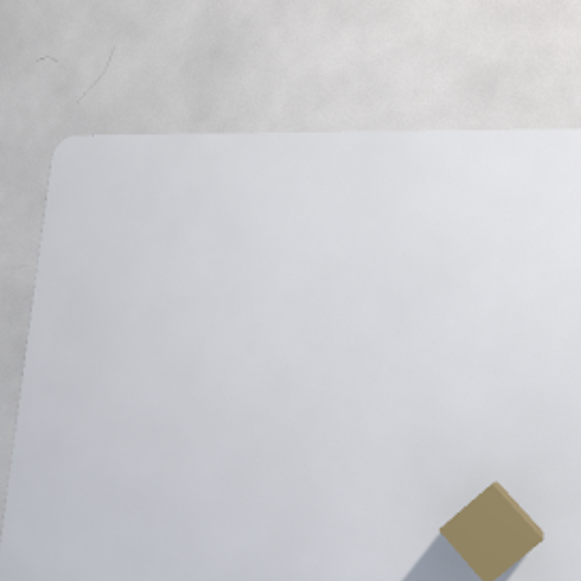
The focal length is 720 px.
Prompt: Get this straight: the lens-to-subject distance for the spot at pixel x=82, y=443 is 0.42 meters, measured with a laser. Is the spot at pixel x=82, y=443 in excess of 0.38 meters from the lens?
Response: yes

